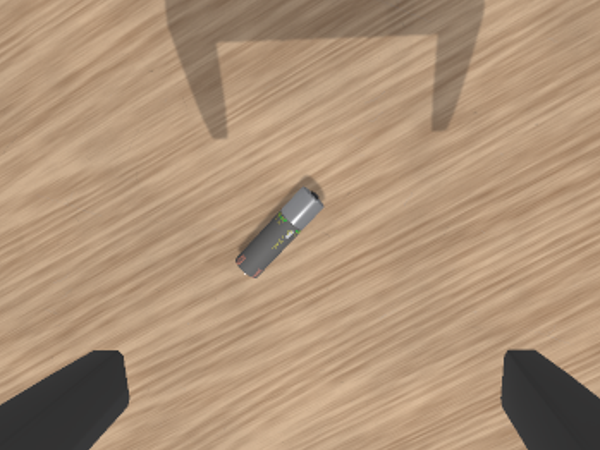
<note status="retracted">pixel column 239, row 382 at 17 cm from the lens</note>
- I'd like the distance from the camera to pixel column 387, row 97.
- 20.6 cm.
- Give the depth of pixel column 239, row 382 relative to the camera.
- 23.7 cm.
